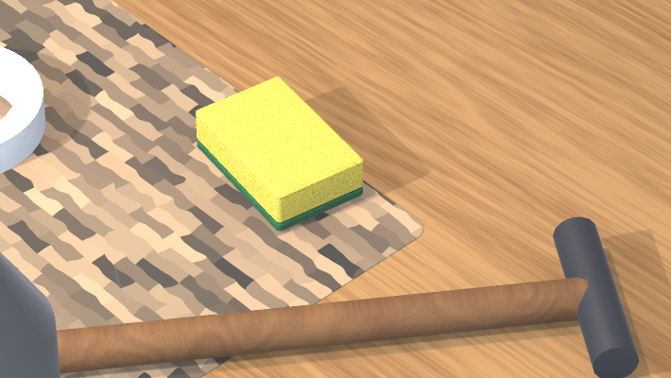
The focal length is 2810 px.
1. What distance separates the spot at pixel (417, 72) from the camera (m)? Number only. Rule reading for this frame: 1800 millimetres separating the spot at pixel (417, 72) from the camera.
1.8
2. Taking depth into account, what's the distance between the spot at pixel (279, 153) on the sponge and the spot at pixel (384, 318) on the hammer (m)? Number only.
0.15
